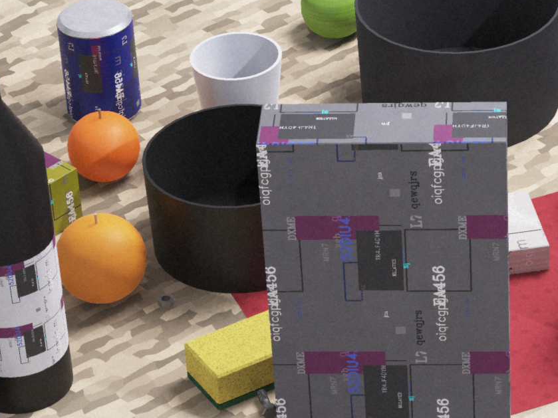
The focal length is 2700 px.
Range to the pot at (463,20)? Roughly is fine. about 9 ft
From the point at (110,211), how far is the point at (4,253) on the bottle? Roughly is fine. about 1 ft
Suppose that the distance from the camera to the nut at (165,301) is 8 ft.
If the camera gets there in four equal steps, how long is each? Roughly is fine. 2 ft
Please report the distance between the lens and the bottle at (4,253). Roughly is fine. about 7 ft
